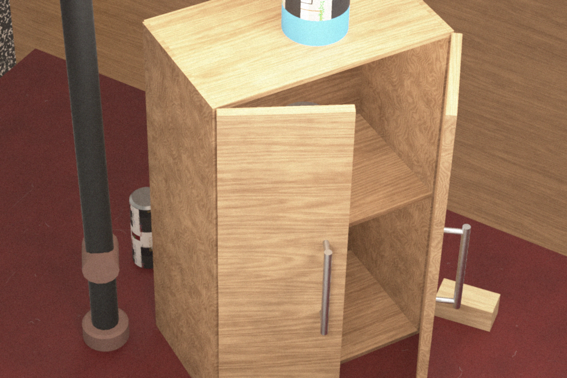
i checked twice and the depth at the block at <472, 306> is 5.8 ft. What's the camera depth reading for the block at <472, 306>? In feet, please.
5.8 ft
